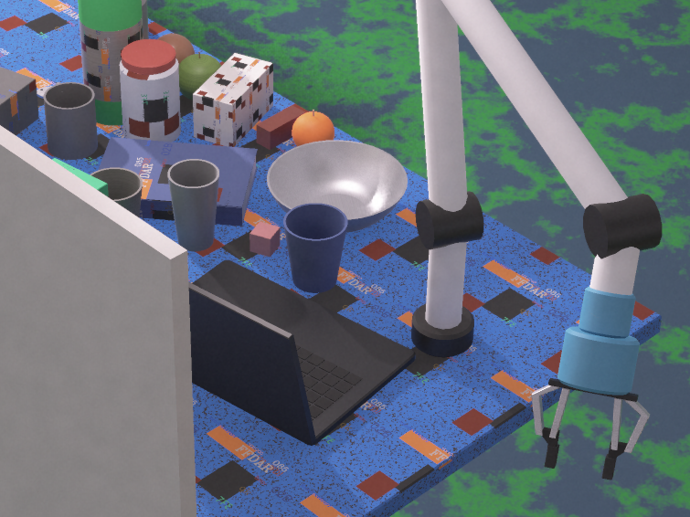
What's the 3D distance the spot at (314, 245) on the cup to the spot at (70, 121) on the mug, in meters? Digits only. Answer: 0.46
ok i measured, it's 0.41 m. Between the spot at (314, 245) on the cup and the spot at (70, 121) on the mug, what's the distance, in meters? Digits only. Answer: 0.41
